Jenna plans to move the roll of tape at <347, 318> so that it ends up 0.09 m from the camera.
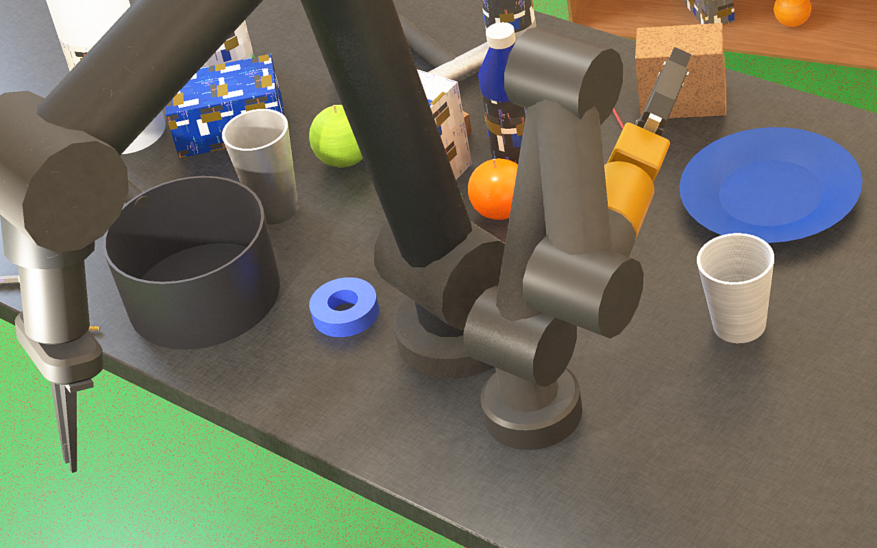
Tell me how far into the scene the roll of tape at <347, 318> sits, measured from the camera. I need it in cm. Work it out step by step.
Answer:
Real span ≈ 6.9 cm
Edges: (312, 315), (377, 299)
Apparent span = √((377 - 312)² + (315 - 299)²) = 67 px
Focal length ≈ 1940 px
Depth = focal length × real span / apparent span = 1940 × 6.9 / 67 = 199.8 cm
